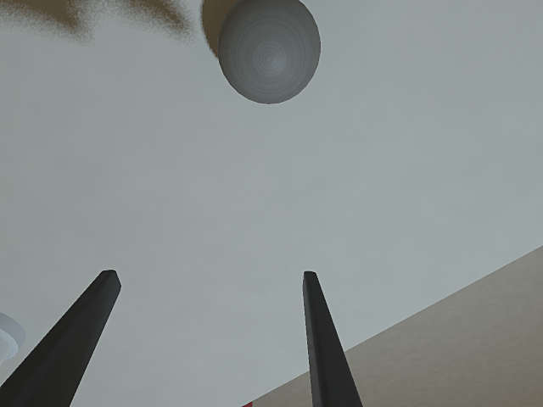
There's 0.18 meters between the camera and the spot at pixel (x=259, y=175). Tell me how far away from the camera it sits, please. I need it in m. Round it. 0.18 meters
